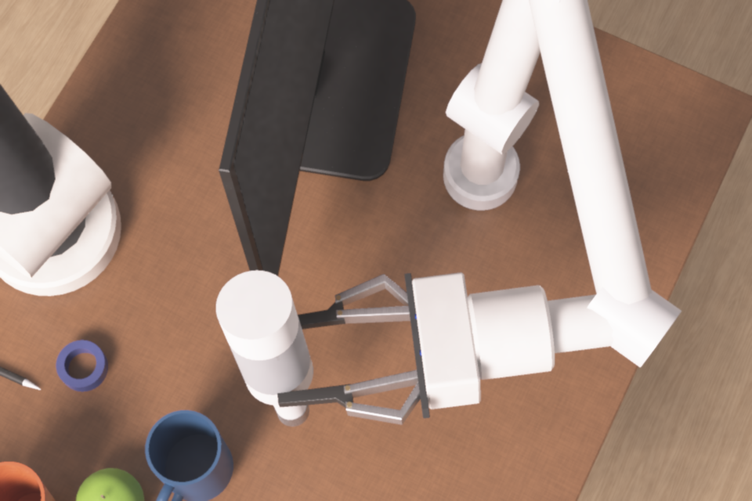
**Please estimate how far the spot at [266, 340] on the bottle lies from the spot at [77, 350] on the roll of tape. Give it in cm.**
37.8 cm

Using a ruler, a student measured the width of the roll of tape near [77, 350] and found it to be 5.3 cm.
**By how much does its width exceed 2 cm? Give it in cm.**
3.3 cm

